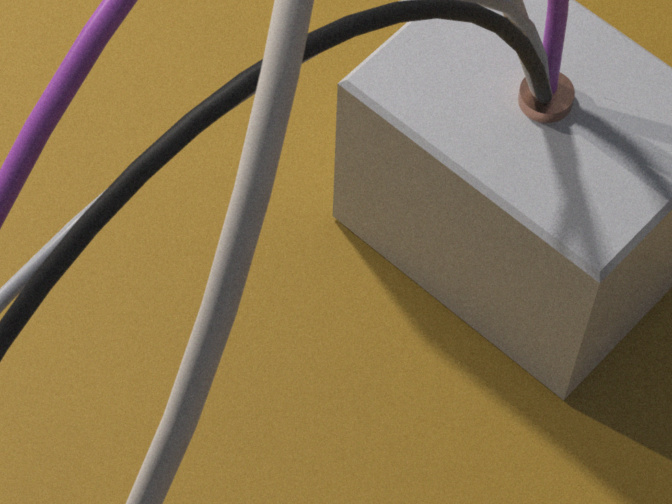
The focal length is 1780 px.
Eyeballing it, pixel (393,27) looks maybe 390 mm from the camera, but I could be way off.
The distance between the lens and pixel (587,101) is 560 mm.
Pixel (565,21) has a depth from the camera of 538 mm.
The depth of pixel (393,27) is 680 mm.
